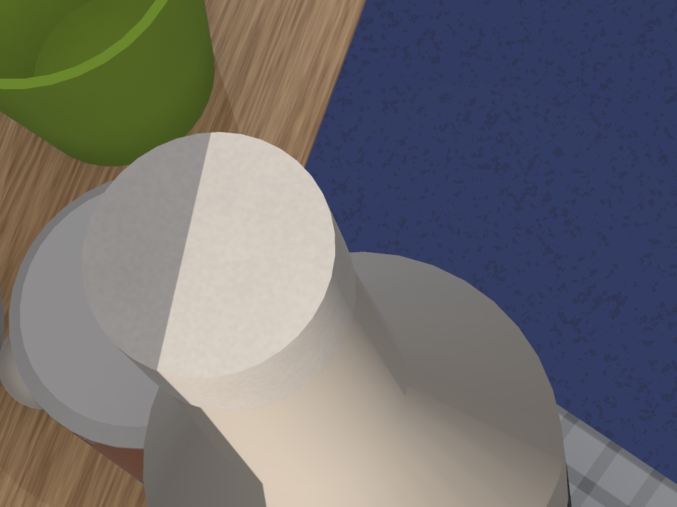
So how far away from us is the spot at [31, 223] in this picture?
I'd estimate 53.2 centimetres.
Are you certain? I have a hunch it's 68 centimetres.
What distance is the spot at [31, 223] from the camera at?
The spot at [31, 223] sits about 53.2 centimetres away.
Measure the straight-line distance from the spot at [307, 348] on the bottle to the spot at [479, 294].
Roughly 11.4 centimetres in a straight line.
